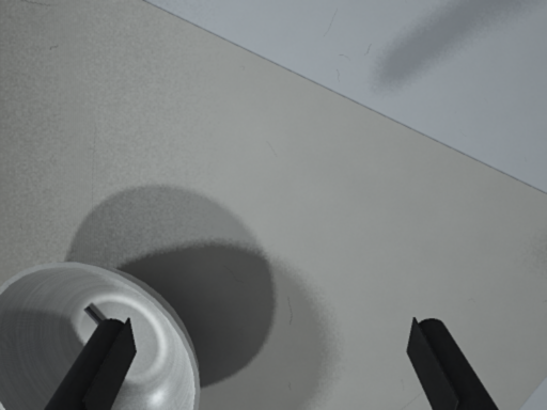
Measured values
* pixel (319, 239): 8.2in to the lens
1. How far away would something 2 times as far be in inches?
16.4in
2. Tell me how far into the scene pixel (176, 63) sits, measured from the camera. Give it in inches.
approx. 7.8in
